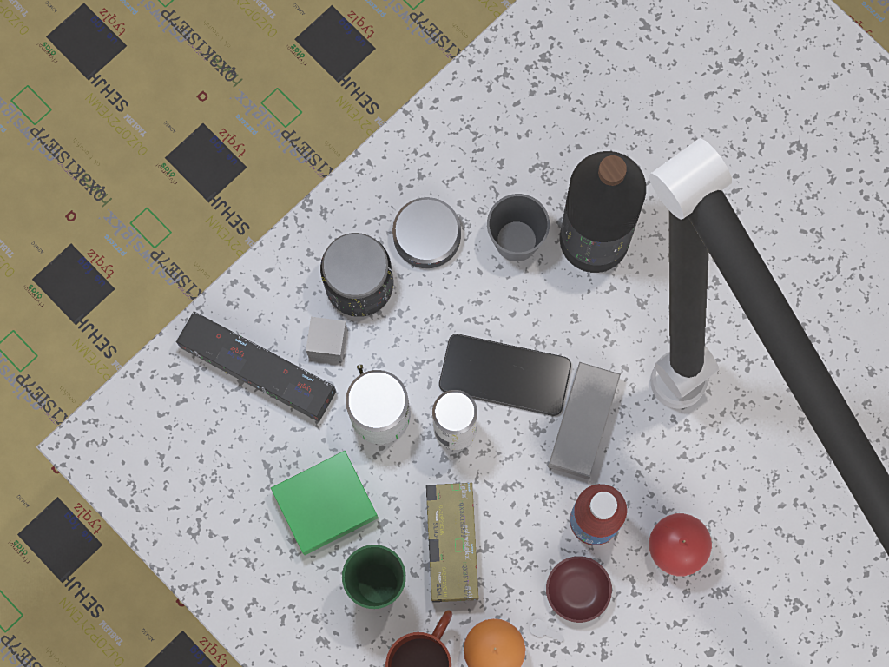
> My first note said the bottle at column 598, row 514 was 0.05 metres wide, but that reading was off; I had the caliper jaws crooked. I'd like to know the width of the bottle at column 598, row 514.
About 0.06 metres.
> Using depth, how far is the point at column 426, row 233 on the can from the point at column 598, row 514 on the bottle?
About 0.43 metres.
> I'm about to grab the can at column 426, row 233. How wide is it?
About 0.08 metres.
